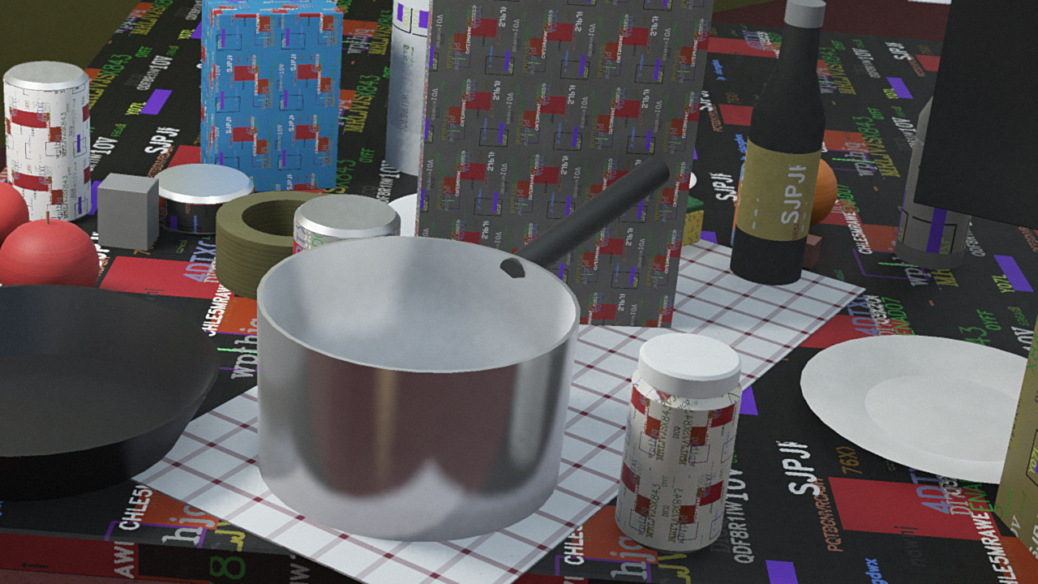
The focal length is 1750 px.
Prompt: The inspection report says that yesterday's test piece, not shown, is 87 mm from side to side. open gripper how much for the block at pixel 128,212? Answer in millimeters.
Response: roughly 47 mm

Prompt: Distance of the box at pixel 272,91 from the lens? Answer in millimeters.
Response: That's 1503 mm.

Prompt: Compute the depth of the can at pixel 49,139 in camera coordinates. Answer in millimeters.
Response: The depth is 1396 mm.

